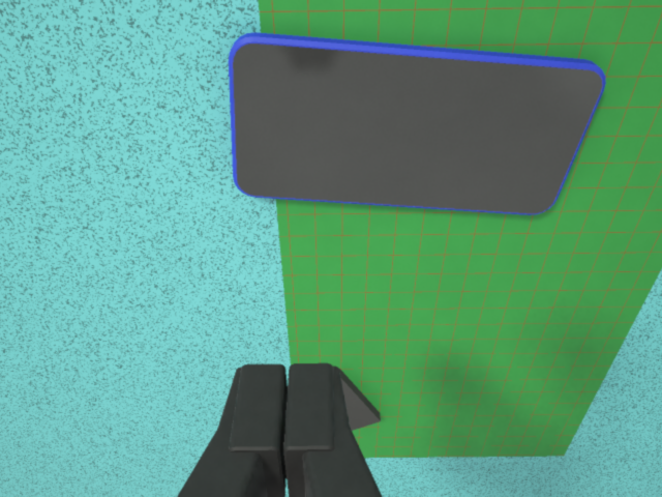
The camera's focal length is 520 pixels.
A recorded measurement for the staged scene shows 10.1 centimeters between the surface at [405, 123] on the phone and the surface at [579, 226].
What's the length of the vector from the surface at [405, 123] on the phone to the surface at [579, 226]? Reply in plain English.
The distance from the surface at [405, 123] on the phone to the surface at [579, 226] is 10.1 centimeters.
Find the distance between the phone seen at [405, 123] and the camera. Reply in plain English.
The z-distance from the camera to the phone seen at [405, 123] is 19.8 centimeters.
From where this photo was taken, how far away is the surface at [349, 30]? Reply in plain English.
Measured from the camera, the surface at [349, 30] is 18.3 centimeters away.
